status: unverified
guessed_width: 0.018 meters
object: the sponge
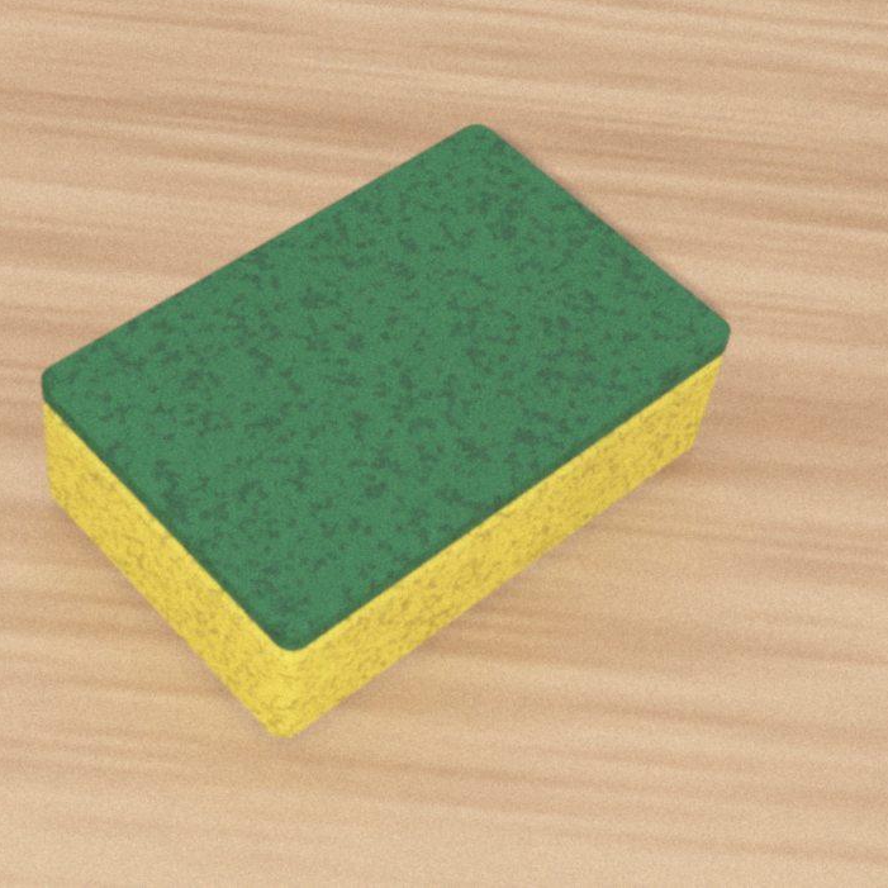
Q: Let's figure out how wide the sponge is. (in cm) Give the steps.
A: Distance from the camera ≈ 34.3 cm
Edges: (267, 240), (511, 576)
Size in pixels = √((511 − 267)² + (576 − 240)²) = 415 px
Focal length ≈ 2000 px
Actual size = distance from the camera × size in pixels / focal length = 34.3 × 415 / 2000 = 7.1 cm
